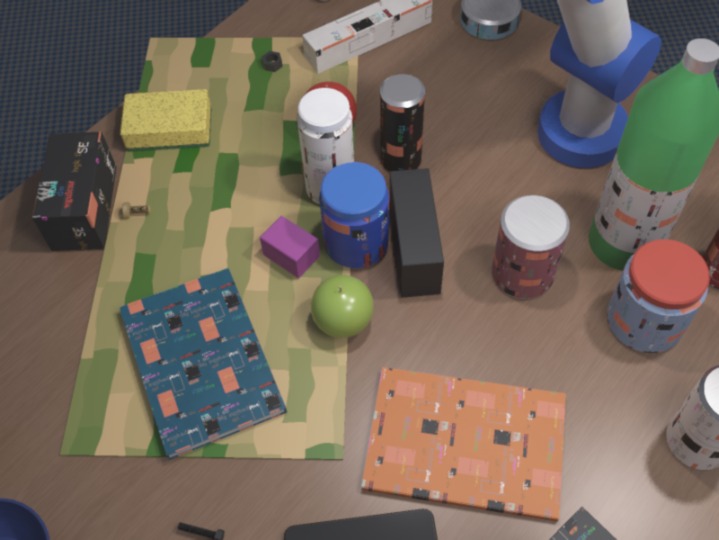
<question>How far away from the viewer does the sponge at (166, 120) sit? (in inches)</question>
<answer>44.6 inches.</answer>
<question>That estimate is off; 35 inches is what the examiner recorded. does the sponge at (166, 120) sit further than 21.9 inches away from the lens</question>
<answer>Yes.</answer>
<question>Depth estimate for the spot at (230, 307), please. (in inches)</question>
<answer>31.1 inches.</answer>
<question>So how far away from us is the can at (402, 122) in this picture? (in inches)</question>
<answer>32 inches.</answer>
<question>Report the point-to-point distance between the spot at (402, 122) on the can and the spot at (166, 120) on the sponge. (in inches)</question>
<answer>9.8 inches.</answer>
